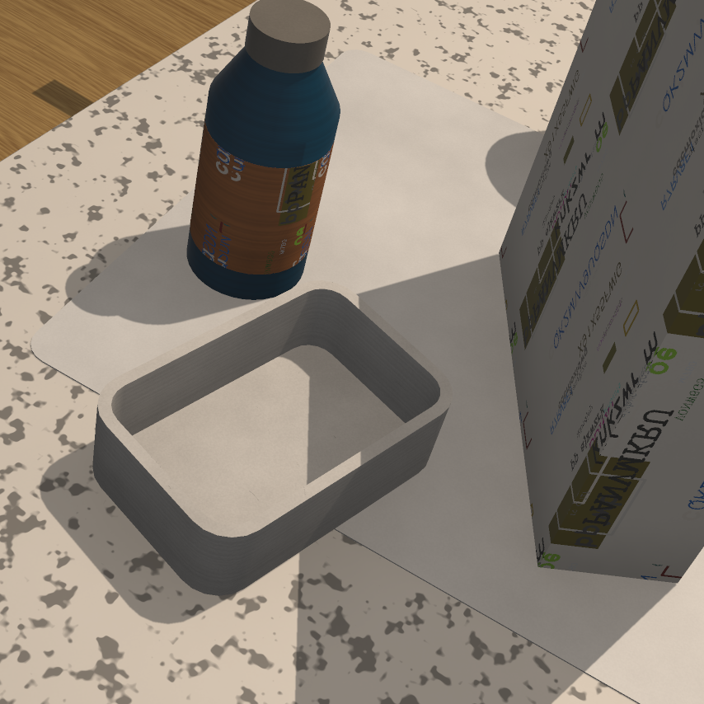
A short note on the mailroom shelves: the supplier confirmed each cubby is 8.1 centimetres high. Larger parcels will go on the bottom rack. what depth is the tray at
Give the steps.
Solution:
True size ≈ 12.3 cm
Opposite edges: (127, 517), (402, 336)
Apparent size = √((402 − 127)² + (517 − 336)²) = 329 px
Focal length ≈ 1260 px
Depth = focal length × true size / apparent size = 1260 × 12.3 / 329 = 47.1 cm
